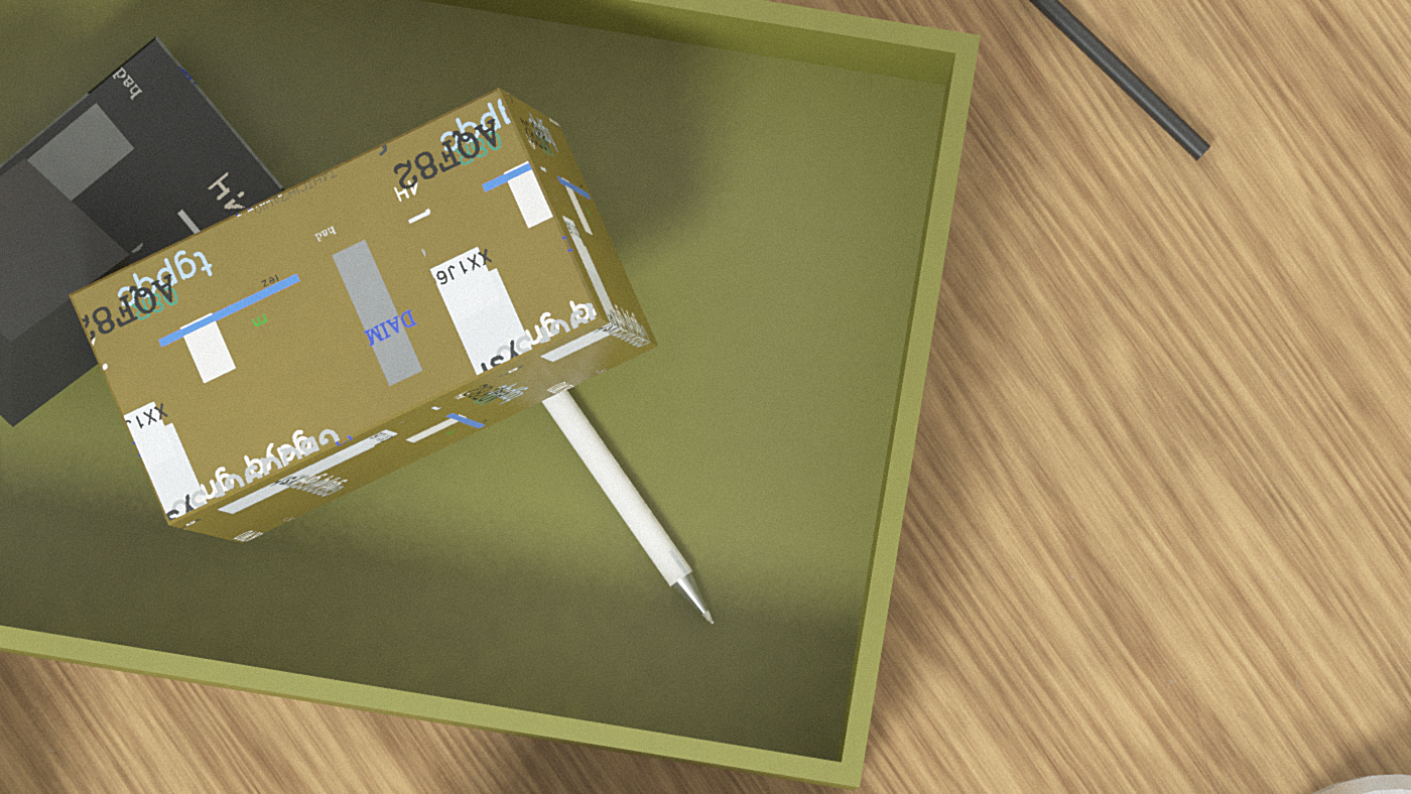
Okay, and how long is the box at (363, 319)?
0.14 meters.
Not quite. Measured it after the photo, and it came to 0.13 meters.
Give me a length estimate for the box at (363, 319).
0.13 meters.
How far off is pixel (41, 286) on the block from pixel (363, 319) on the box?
0.09 meters.
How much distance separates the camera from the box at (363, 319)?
1.58 meters.
